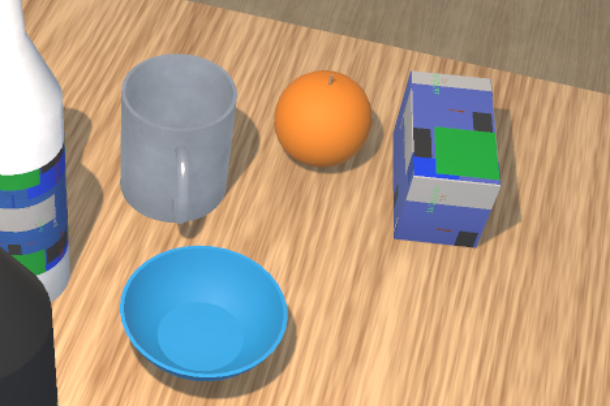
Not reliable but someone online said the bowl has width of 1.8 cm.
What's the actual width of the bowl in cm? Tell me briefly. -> The bowl measures 12.6 cm across.
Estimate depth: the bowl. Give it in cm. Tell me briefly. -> Measured from the camera, the bowl is 87.1 cm away.
